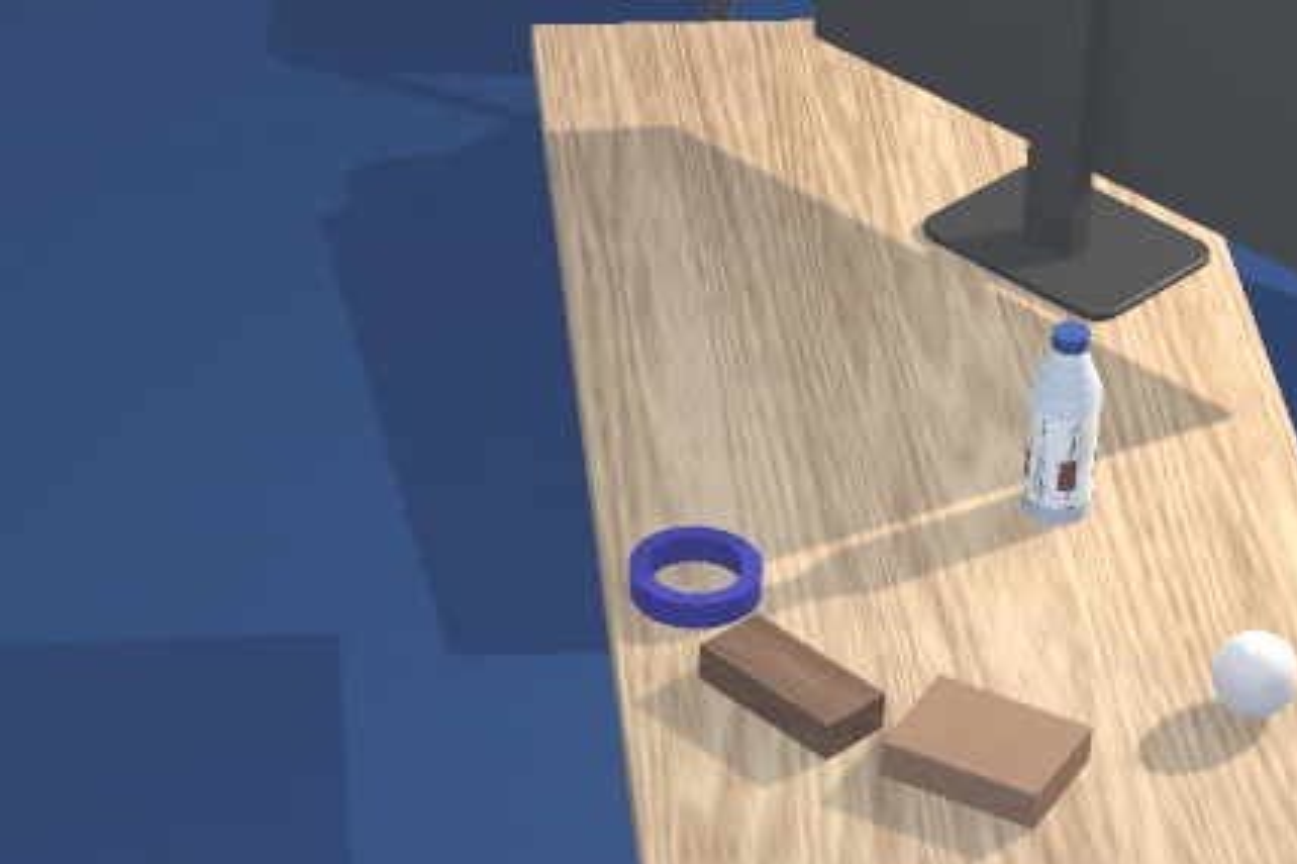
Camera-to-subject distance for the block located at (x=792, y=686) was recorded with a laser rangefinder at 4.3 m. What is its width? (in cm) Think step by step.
Distance ~ 430.0 cm (given)
Opposite edges: (768, 723), (813, 651)
Apparent size = sqrt((813 - 768)**2 + (723 - 651)**2) = 85 px
Focal length ~ 4240 px
Actual size = distance * apparent size / focal length = 430.0 * 85 / 4240 = 8.6 cm
